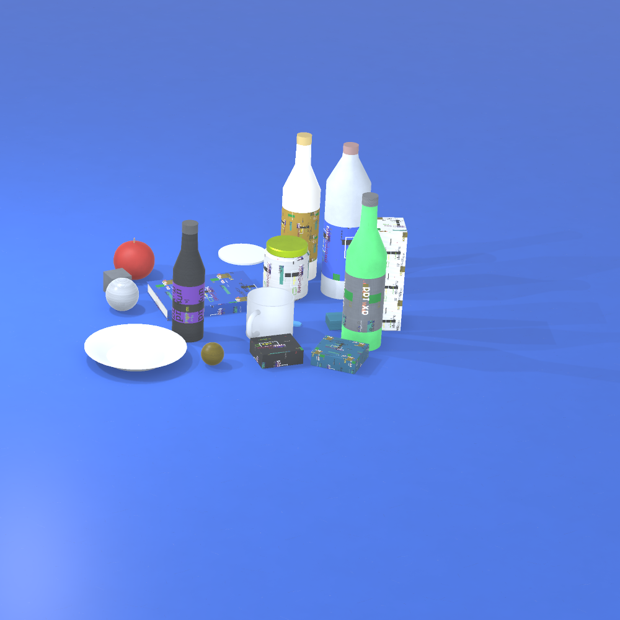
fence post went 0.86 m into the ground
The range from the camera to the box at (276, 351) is 3.52 m.
